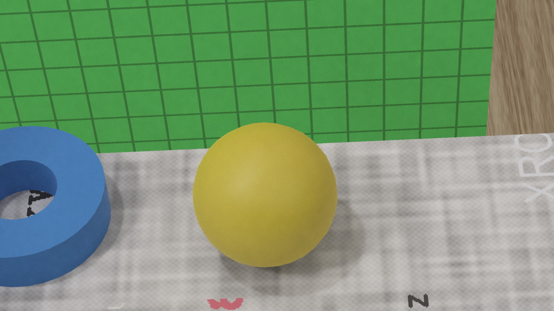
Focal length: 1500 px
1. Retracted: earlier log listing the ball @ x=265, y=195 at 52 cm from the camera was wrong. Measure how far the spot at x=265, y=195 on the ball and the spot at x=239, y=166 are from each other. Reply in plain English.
About 1.5 cm apart.
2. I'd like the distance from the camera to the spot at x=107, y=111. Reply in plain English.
Close to 113.2 cm.
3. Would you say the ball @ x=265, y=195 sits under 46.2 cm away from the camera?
Nope
